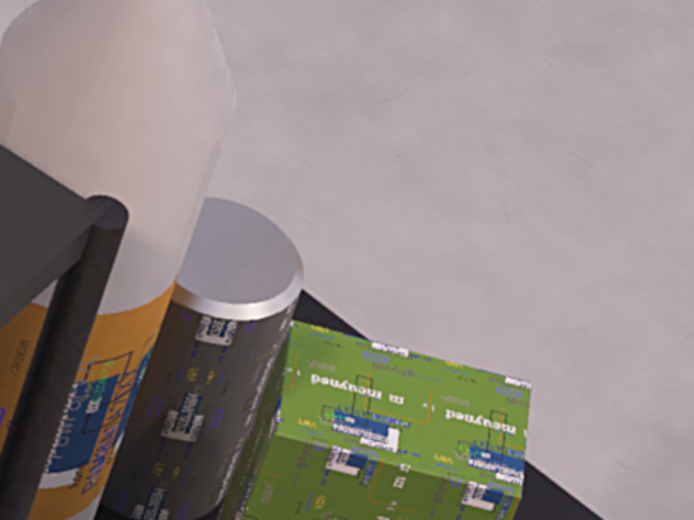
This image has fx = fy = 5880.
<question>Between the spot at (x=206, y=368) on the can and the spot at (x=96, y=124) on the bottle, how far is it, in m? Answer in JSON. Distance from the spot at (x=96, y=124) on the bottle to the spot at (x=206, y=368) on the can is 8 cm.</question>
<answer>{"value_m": 0.08}</answer>
